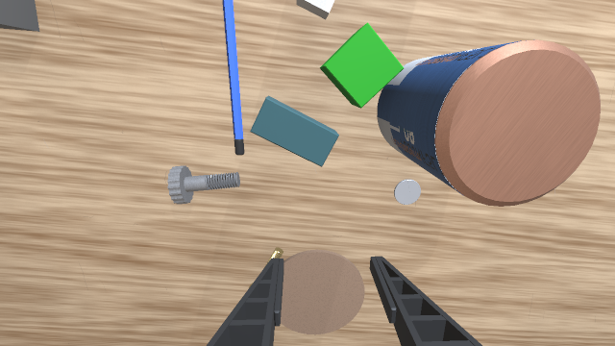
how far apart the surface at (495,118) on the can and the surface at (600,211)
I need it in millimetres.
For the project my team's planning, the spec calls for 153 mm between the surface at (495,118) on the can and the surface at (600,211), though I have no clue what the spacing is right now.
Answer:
approx. 233 mm
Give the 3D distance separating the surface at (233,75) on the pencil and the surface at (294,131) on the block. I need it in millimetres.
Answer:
approx. 59 mm
